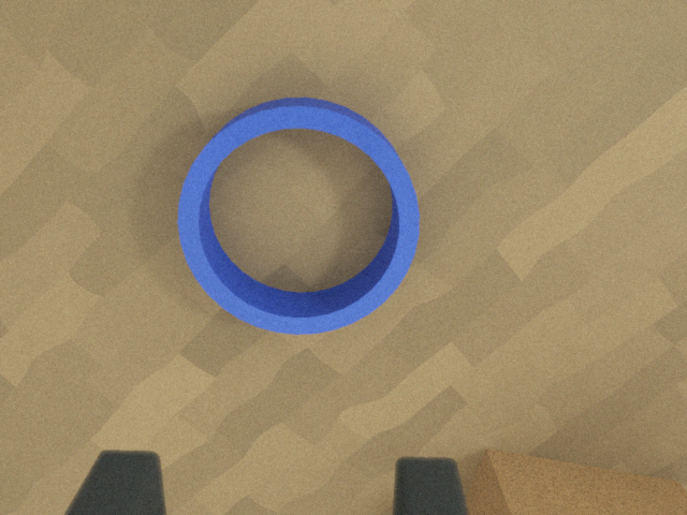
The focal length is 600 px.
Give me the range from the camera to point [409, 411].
around 0.292 metres

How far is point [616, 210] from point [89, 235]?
around 0.222 metres

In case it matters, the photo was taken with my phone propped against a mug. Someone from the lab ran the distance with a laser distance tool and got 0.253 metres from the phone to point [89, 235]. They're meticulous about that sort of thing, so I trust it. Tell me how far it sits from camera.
0.253 metres

